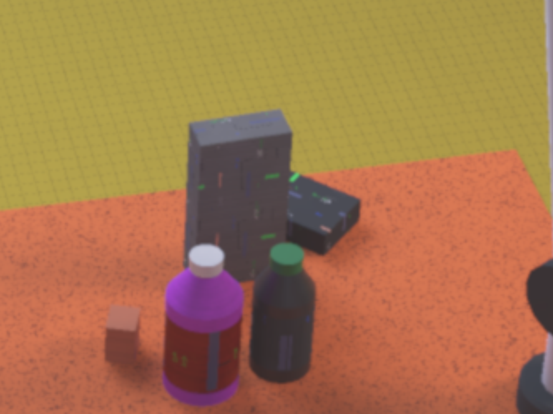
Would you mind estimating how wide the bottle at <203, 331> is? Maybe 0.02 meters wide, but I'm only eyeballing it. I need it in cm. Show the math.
Distance: about 266.8 cm
Edges: (165, 323), (242, 327)
Size in pixels = sqrt((242 - 165)^2 + (327 - 323)^2) = 77 px
Focal length: about 2990 px
Physical size = distance * size in pixels / focal length = 266.8 * 77 / 2990 = 6.9 cm
